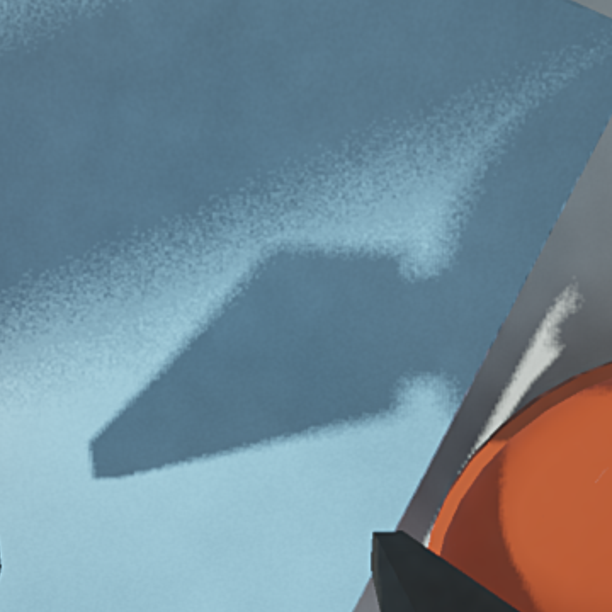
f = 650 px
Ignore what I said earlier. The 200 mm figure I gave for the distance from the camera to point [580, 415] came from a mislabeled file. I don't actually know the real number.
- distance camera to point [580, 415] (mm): 159
